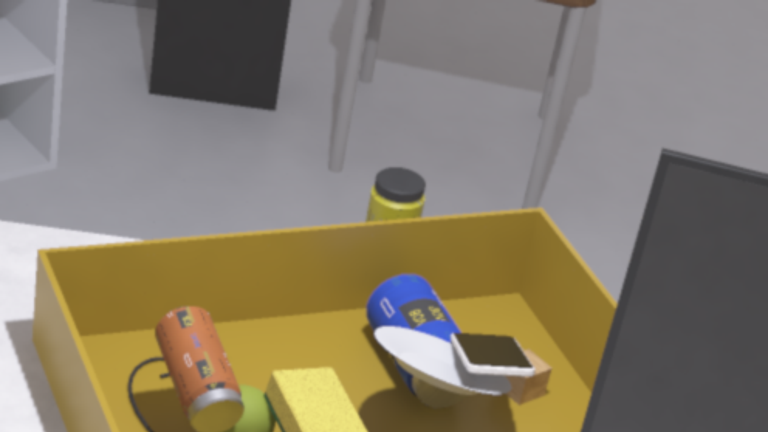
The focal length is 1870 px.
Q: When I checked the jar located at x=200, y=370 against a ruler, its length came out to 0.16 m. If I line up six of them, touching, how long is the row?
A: 0.96 m.
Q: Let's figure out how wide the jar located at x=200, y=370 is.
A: 0.07 m.
